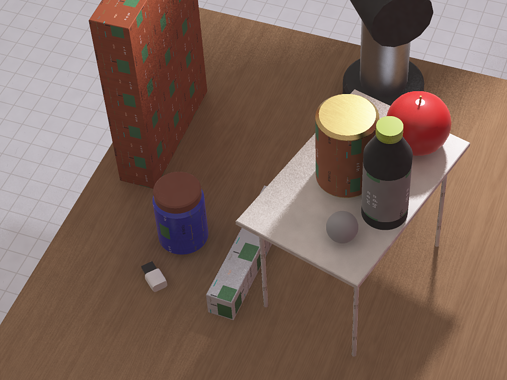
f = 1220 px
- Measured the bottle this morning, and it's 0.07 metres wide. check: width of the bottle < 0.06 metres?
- No.
